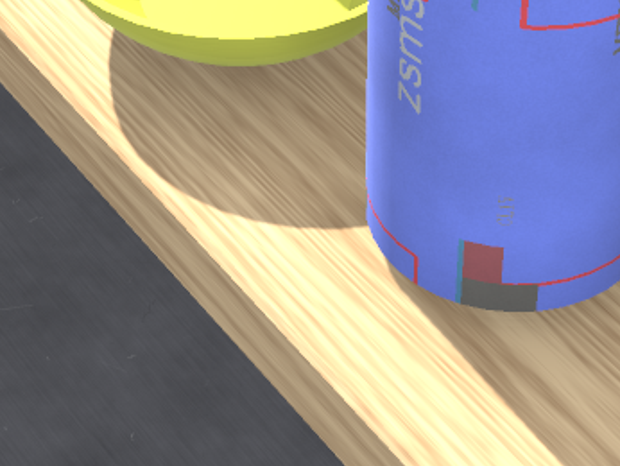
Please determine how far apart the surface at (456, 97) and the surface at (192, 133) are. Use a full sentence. Going straight from the surface at (456, 97) to the surface at (192, 133) covers 12.5 centimetres.
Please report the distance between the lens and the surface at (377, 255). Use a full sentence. Measured from the camera, the surface at (377, 255) is 57.3 centimetres away.
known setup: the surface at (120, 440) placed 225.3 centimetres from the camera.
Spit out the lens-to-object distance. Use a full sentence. The depth of the surface at (120, 440) is 225.3 centimetres.
